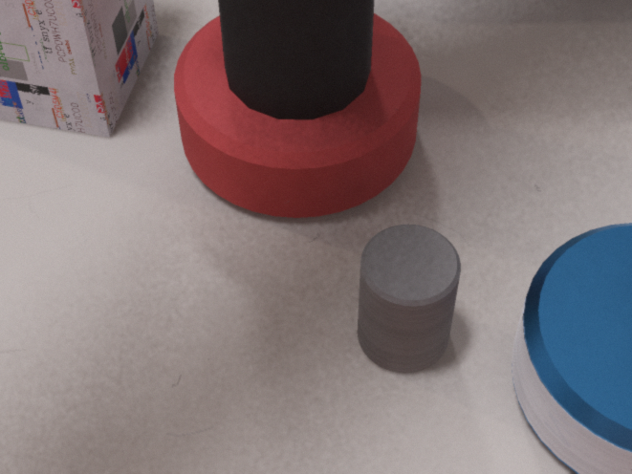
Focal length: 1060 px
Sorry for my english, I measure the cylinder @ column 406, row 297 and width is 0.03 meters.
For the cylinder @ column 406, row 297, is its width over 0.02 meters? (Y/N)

Y

